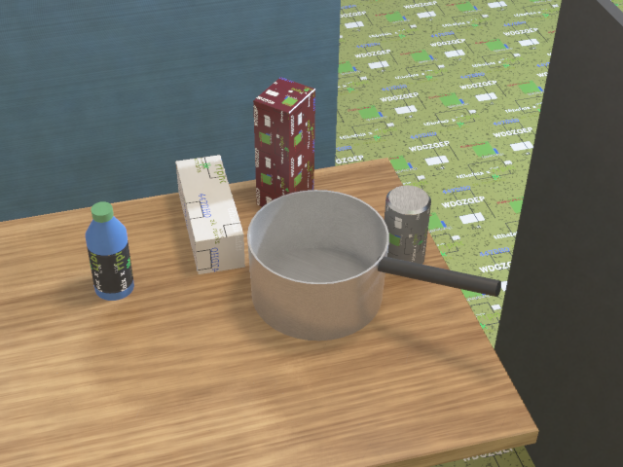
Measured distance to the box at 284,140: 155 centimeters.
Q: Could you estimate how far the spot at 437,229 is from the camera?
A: 267 centimeters
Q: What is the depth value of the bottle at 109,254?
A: 144 centimeters
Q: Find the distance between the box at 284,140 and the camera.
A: 155 centimeters
